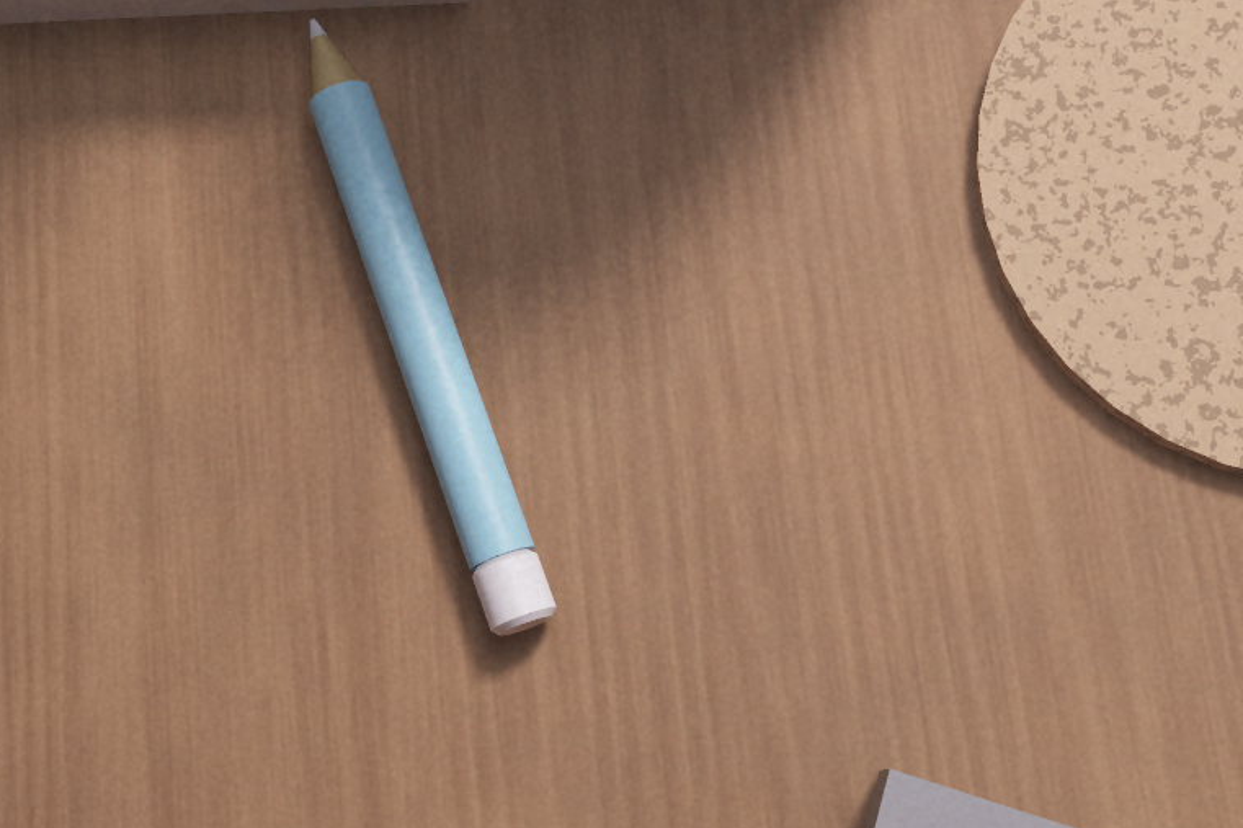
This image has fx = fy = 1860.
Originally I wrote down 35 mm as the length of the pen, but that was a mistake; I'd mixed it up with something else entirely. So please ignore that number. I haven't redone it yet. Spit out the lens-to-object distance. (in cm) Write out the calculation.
Real span ~ 10.1 cm
Opposite edges: (310, 22), (527, 628)
Span in pixels = sqrt((527 - 310)**2 + (628 - 22)**2) = 644 px
Distance from the camera = focal length * real span / span in pixels = 1860 * 10.1 / 644 = 29.2 cm
